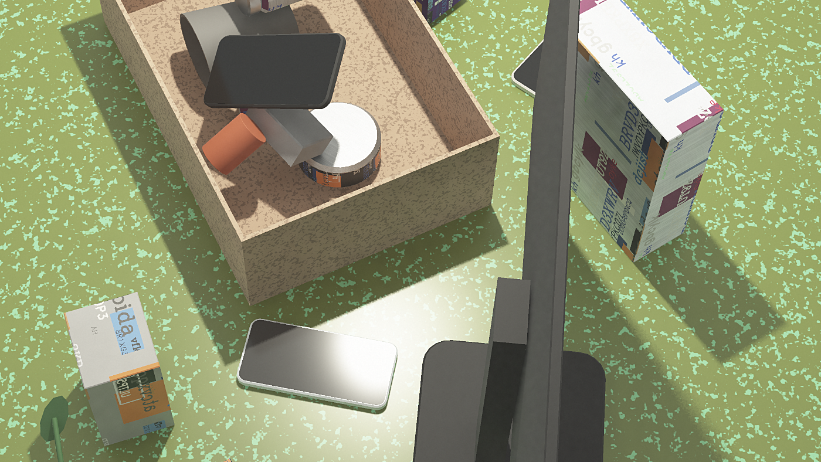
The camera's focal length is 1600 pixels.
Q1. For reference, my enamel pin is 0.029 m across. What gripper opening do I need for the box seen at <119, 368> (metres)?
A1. I'd estimate 0.06 m.

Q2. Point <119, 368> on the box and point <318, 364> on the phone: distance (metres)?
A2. roughly 0.21 m

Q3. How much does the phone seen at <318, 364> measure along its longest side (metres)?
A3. Probably 0.14 m.

